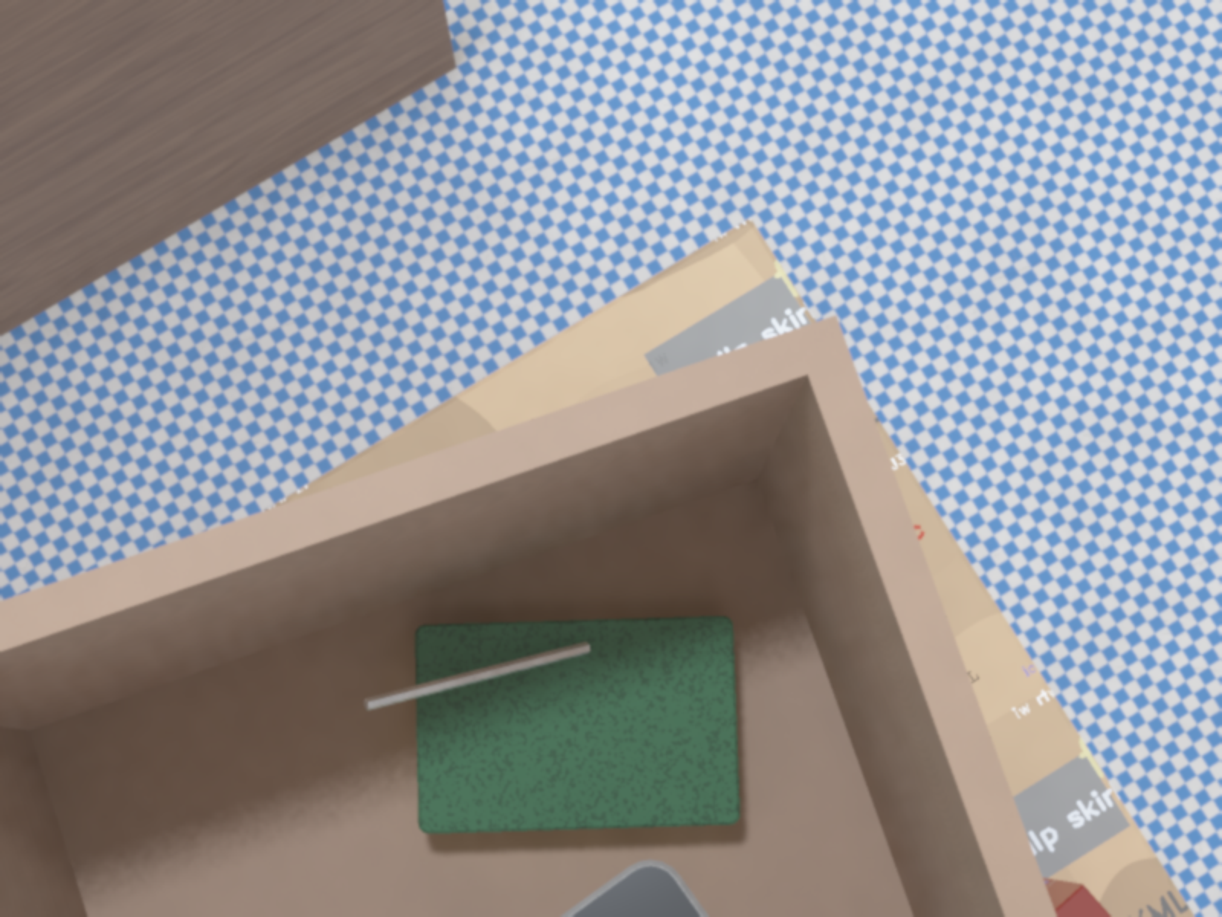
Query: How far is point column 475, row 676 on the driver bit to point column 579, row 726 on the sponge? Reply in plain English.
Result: Between point column 475, row 676 on the driver bit and point column 579, row 726 on the sponge, the distance is 0.043 meters.
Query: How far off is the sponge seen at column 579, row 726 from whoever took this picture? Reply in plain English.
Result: In camera coordinates, the sponge seen at column 579, row 726 has a depth of 0.841 meters.
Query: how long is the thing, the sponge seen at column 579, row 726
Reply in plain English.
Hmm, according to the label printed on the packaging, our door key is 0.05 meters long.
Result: The overall length of the sponge seen at column 579, row 726 works out to 0.11 meters.
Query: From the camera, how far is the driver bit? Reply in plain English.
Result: The driver bit sits 0.824 meters from the camera.
